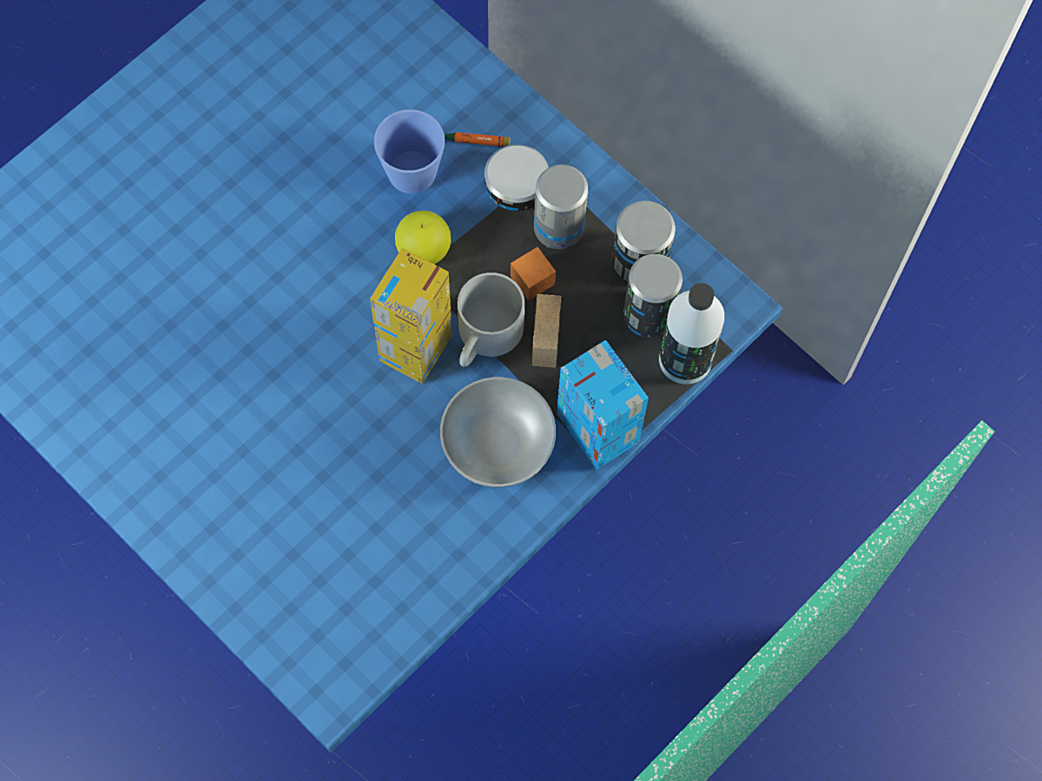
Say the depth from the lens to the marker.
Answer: 8.5 feet.
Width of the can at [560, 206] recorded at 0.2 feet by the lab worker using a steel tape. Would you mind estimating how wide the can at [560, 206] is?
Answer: 0.2 feet.
